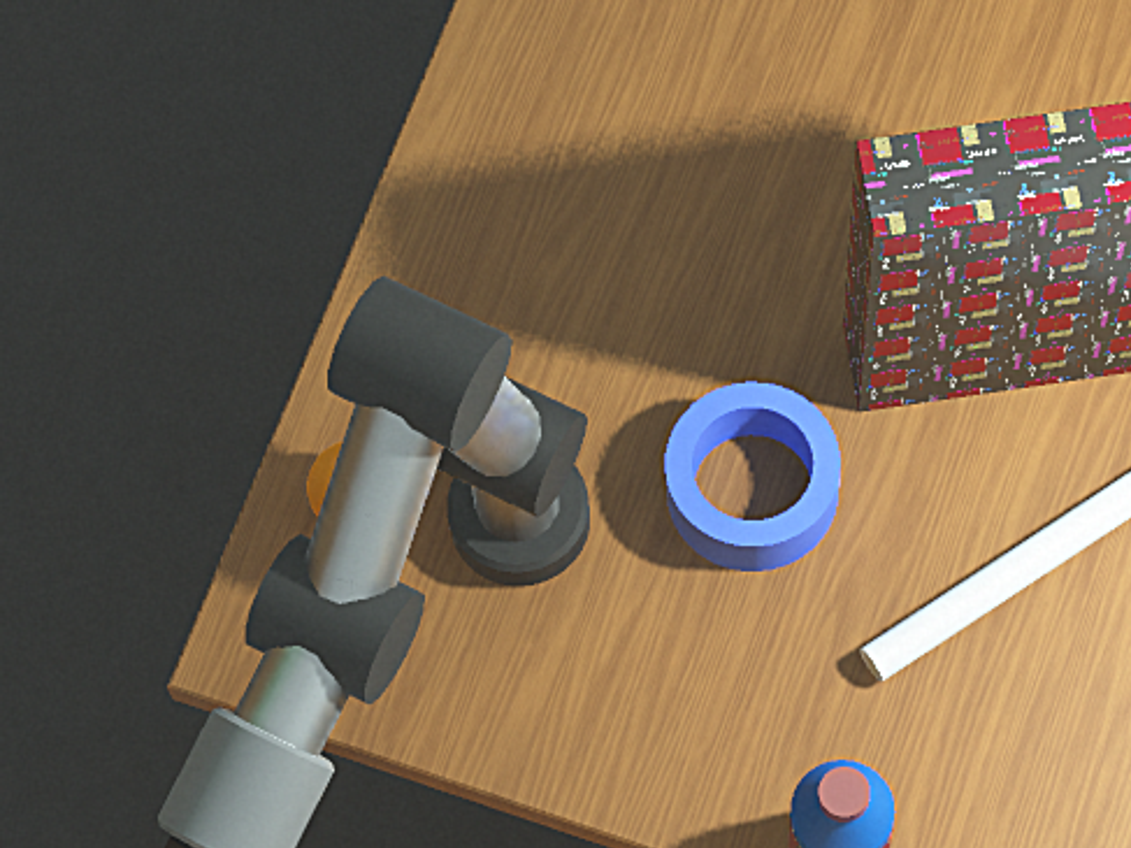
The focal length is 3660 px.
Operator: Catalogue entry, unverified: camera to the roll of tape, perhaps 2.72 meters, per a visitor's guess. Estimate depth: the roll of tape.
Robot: About 2.32 meters.
